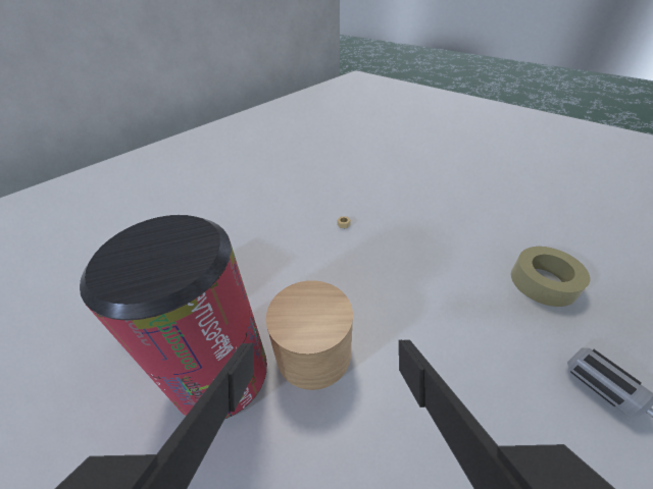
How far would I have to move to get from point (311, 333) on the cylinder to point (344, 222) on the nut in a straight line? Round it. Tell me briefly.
Looks like 17 cm.

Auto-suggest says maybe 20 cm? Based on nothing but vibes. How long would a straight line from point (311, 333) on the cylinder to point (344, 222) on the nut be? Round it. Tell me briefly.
Estimated: 17 cm.

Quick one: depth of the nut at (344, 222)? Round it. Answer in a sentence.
The nut at (344, 222) sits about 34 cm away.

